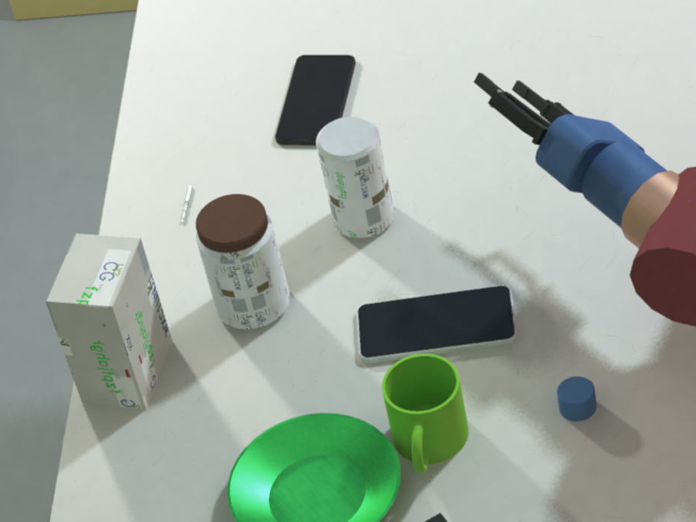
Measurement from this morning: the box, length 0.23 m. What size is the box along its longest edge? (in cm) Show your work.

Real size ≈ 23.0 cm, as given
So the length is 23.0 cm.
